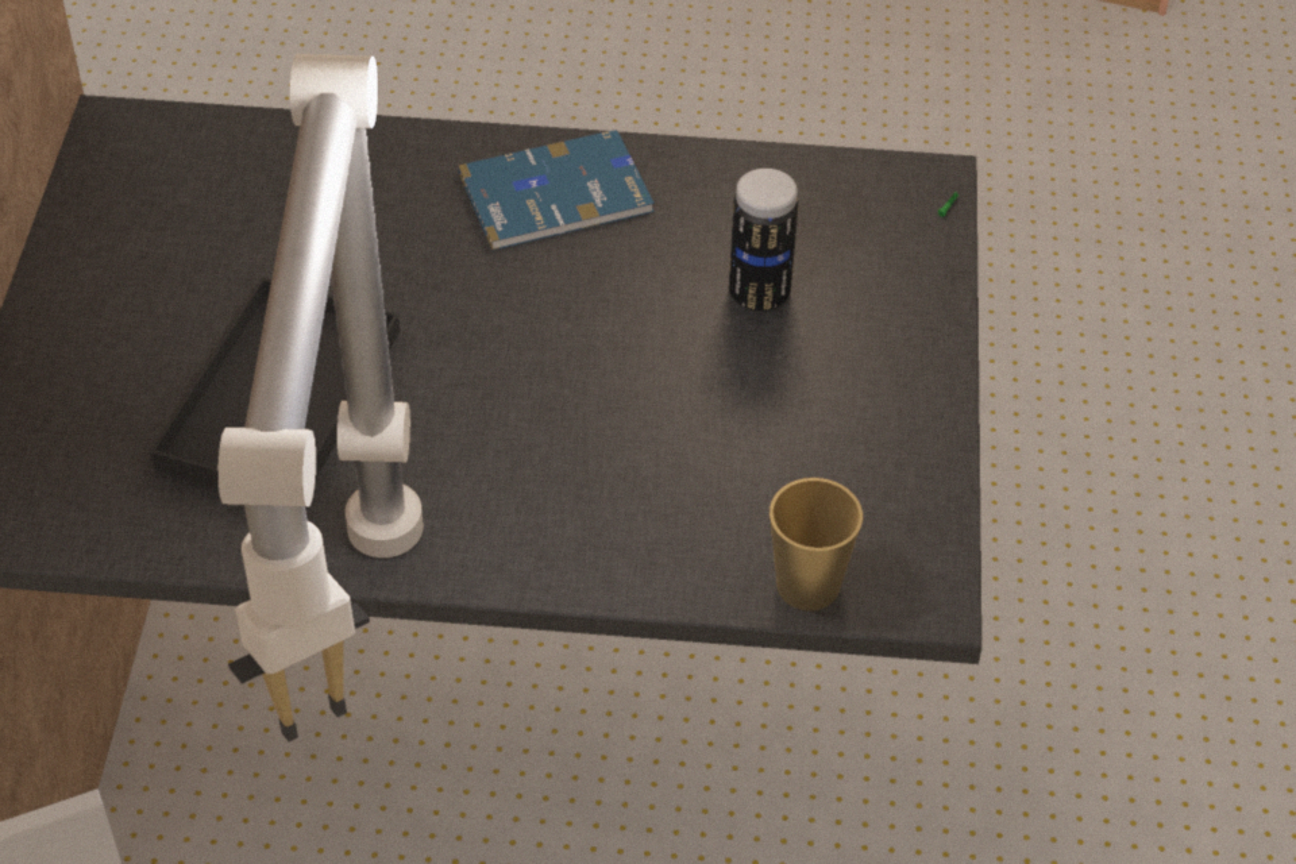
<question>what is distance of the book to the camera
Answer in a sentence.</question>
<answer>Relative to the camera, the book sits at a depth of 2.5 m.</answer>
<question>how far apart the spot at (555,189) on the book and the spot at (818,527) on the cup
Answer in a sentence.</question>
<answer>The direct distance between the spot at (555,189) on the book and the spot at (818,527) on the cup works out to 0.56 m.</answer>
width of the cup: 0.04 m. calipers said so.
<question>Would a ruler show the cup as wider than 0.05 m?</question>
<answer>no</answer>
